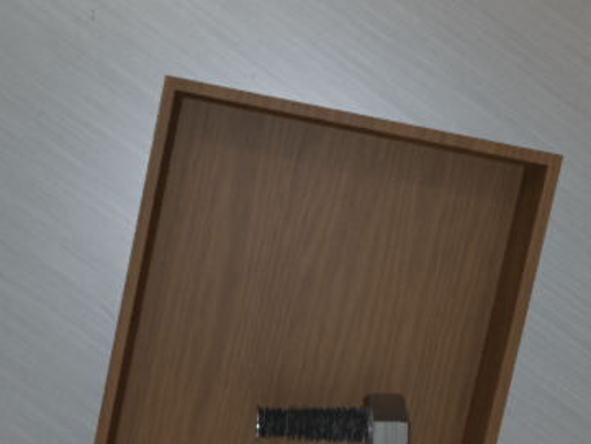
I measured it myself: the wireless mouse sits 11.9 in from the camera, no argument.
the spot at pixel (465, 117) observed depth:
7.6 in
